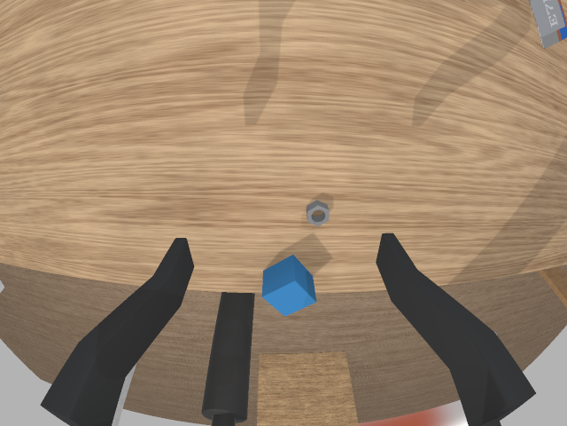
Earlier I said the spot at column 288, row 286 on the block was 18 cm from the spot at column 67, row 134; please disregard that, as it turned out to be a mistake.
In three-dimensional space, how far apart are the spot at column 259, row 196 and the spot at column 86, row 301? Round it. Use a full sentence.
The direct distance between the spot at column 259, row 196 and the spot at column 86, row 301 works out to 218 cm.

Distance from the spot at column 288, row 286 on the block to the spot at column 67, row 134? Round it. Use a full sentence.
In the real scene, the spot at column 288, row 286 on the block and the spot at column 67, row 134 are separated by 22 cm, point to point.

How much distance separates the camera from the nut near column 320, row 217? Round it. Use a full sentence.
The range from the camera to the nut near column 320, row 217 is 21 cm.

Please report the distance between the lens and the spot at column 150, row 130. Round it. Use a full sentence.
Along the camera's viewing axis, the spot at column 150, row 130 is 17 cm out.

